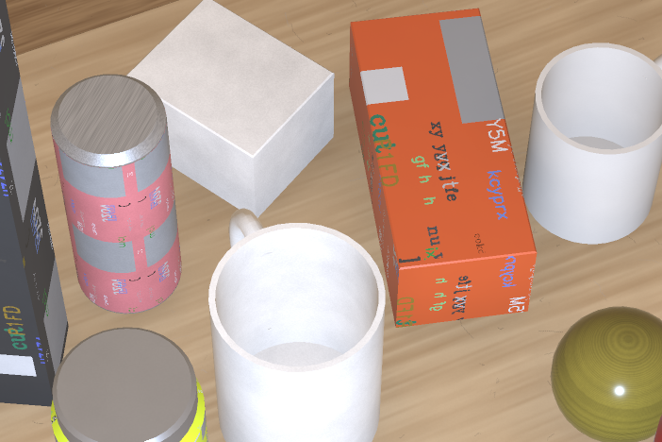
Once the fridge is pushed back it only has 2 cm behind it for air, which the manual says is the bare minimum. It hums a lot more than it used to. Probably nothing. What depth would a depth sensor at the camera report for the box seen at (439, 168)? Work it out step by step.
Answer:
Physical size: about 16.4 cm
Edge pixels: (413, 15), (471, 318)
Size in pixels = sqrt((471 - 413)^2 + (318 - 15)^2) = 309 px
Focal length: about 2150 px
Distance from the camera = focal length * physical size / size in pixels = 2150 * 16.4 / 309 = 114.1 cm
